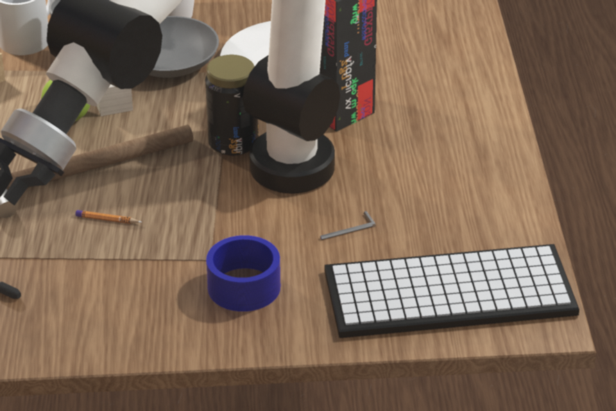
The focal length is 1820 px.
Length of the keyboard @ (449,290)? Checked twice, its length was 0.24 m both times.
0.24 m
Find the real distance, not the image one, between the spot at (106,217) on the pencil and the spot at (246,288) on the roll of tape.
0.21 m
